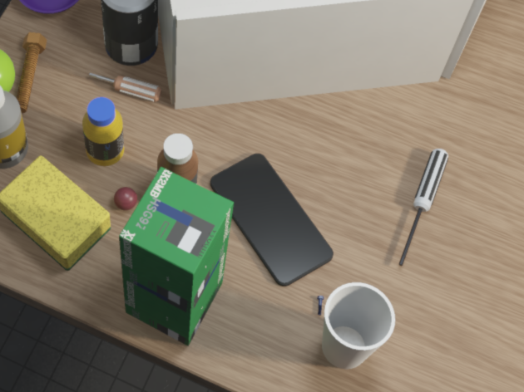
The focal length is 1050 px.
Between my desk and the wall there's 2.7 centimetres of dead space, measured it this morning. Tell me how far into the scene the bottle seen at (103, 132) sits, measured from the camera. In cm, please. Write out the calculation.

Physical size ≈ 4.3 cm
Edges: (83, 133), (122, 130)
Apparent size = √((122 - 83)² + (133 - 130)²) = 39 px
Depth = focal length × physical size / apparent size = 1050 × 4.3 / 39 = 115.8 cm
